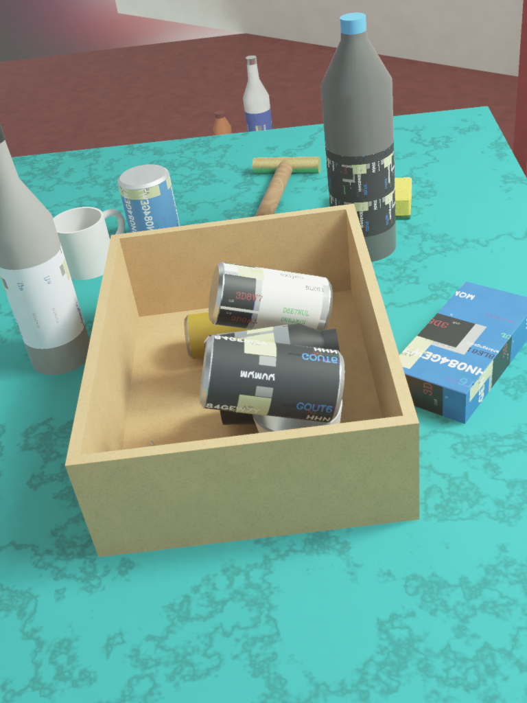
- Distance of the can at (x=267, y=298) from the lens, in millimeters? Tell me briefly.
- In camera coordinates, the can at (x=267, y=298) has a depth of 854 mm.
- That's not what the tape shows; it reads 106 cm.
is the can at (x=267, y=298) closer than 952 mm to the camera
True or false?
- False.
